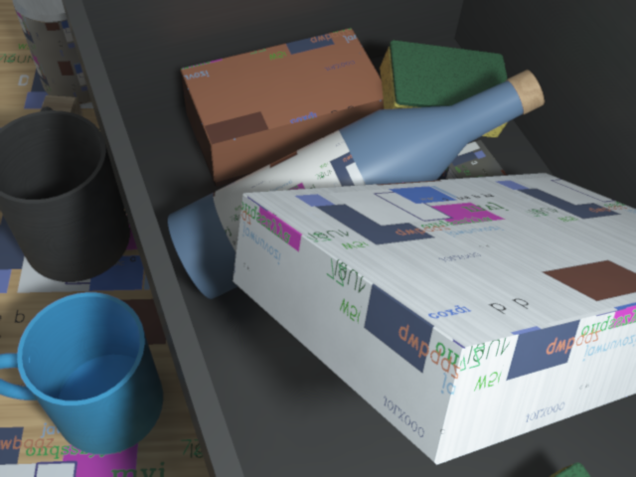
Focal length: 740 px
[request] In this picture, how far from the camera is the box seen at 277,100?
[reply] ~66.3 cm.
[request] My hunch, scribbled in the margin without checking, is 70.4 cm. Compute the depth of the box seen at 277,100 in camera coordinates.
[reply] ~66.3 cm.
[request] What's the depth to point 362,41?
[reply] ~76.3 cm.
